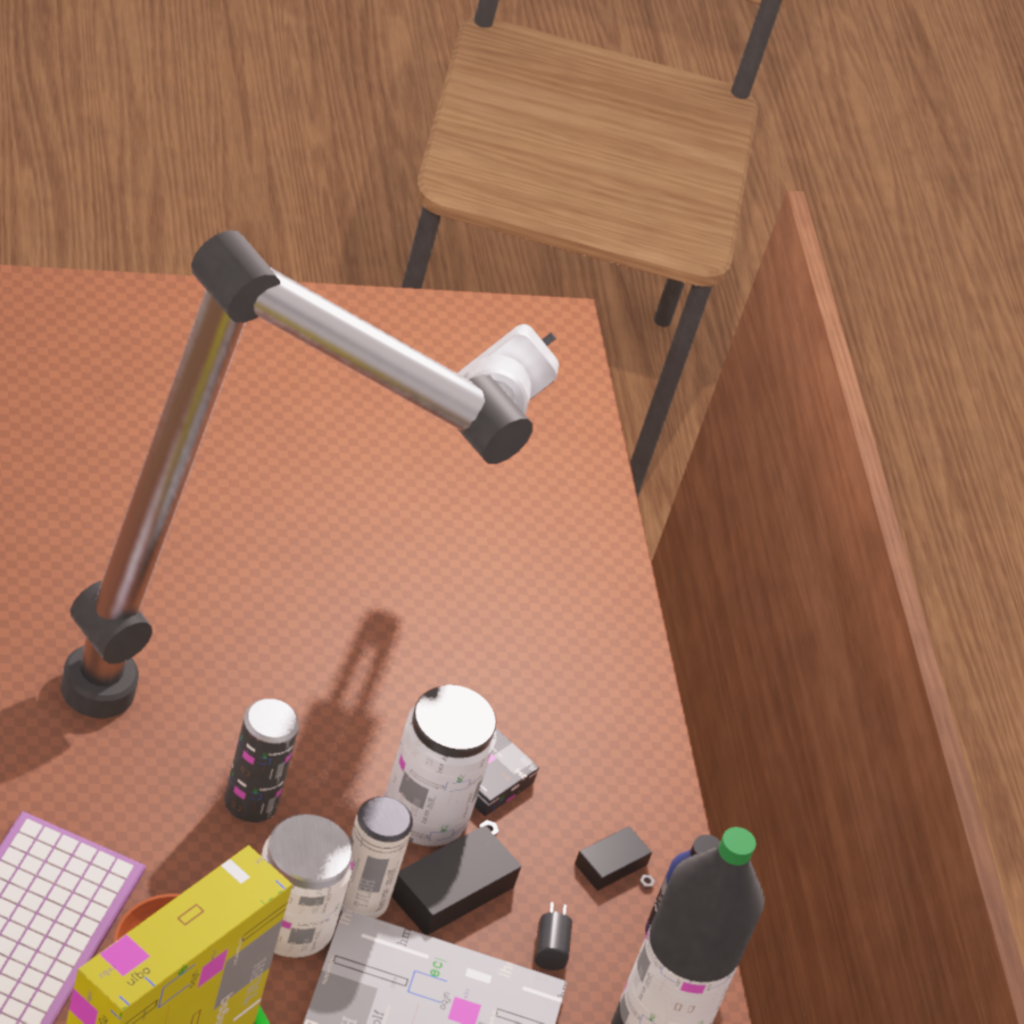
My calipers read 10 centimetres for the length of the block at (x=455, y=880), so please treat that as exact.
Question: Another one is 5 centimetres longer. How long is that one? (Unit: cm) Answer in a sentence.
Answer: That would be 15 centimetres.

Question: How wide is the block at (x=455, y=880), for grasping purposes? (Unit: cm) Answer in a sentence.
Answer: The width of the block at (x=455, y=880) is 6 centimetres.

